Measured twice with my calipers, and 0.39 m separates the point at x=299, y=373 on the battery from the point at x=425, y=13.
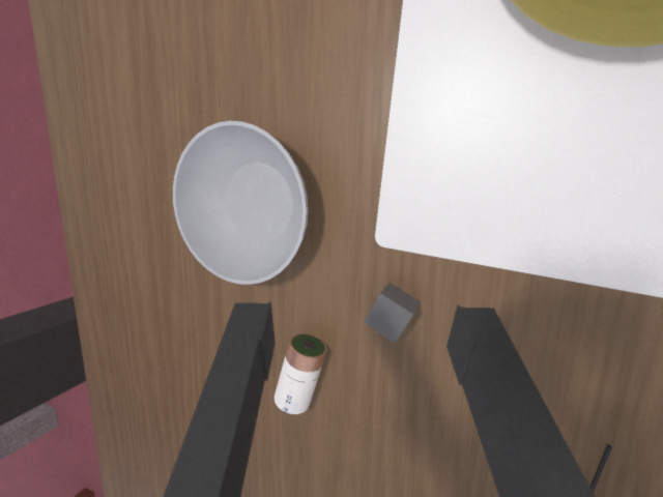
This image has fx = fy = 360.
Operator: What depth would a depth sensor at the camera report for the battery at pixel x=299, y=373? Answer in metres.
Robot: 0.414 m.
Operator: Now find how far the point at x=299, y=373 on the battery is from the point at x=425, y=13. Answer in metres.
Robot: 0.39 m.
